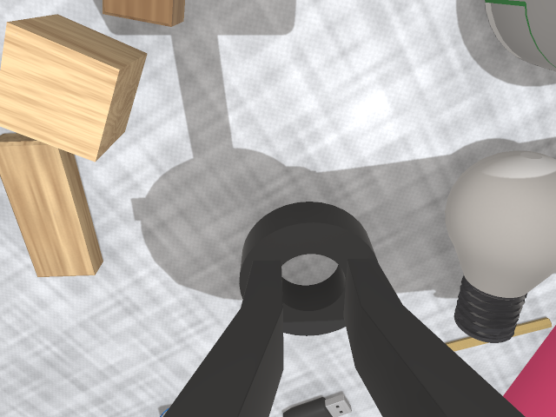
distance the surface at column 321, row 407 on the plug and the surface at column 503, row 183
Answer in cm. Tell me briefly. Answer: Around 16.7 centimeters, point to point.
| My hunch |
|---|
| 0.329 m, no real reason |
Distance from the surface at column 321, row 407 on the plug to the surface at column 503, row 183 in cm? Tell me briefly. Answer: 16.7 centimeters
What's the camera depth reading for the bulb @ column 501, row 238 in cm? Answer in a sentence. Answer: That's 14.9 centimeters.
